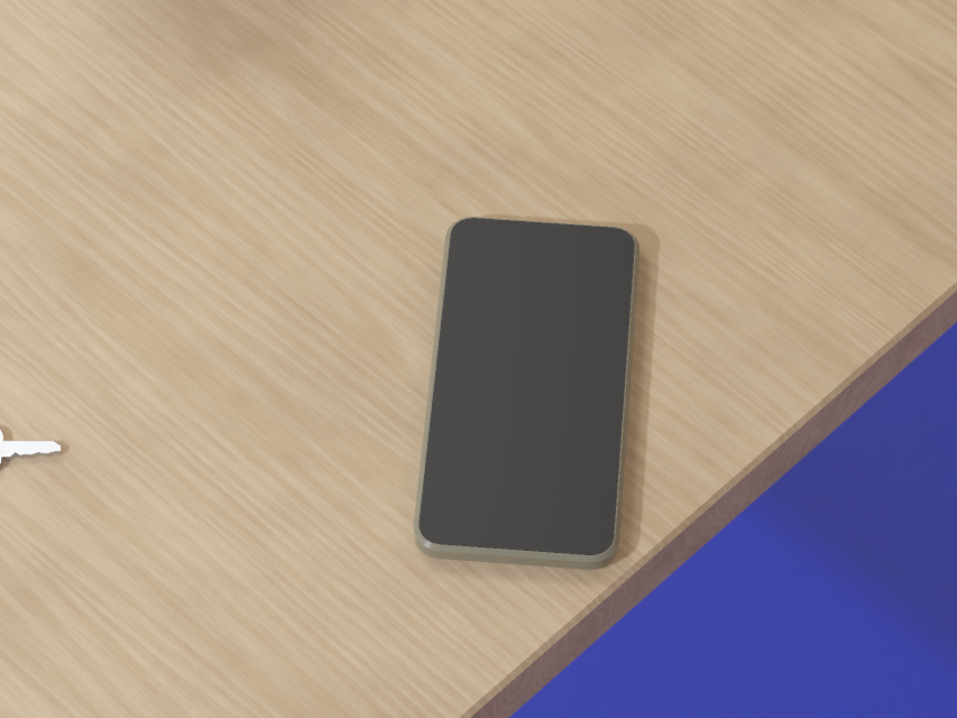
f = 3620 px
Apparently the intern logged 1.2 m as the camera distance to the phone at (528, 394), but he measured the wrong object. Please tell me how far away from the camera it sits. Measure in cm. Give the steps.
Actual size ≈ 7.5 cm
Endpoints: (429, 385), (628, 399)
Size in pixels = √((628 - 429)² + (399 - 385)²) = 199 px
Distance from the camera = focal length × actual size / size in pixels = 3620 × 7.5 / 199 = 136.4 cm
